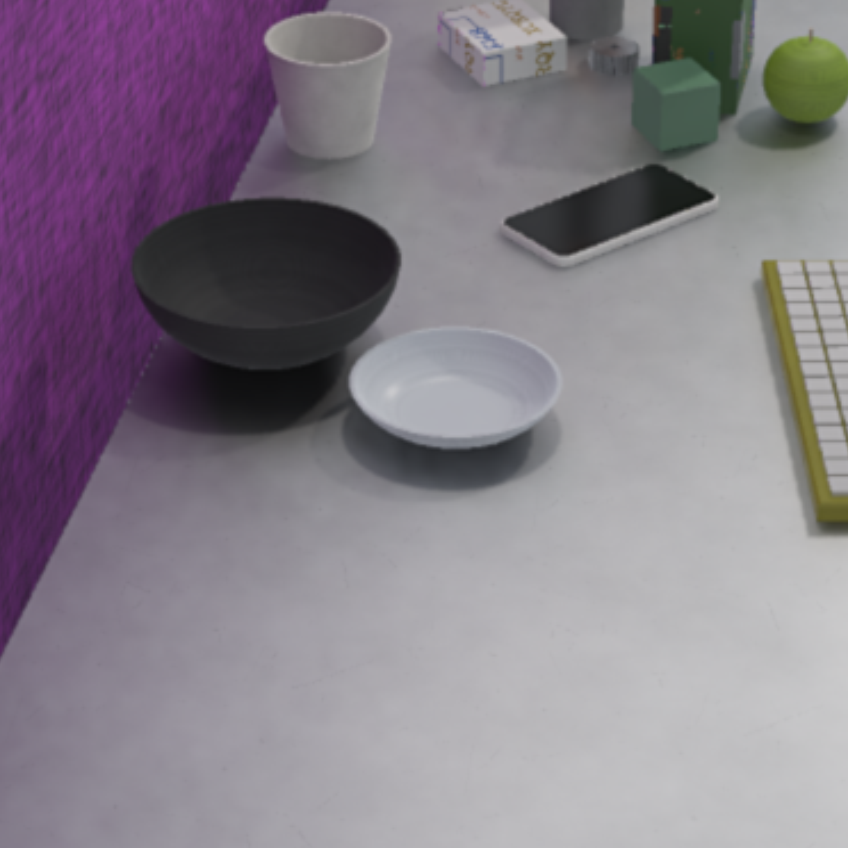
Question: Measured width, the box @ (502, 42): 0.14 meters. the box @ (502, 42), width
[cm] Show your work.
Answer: Real span ≈ 14.0 cm (as stated)
Answer: 14.0 cm
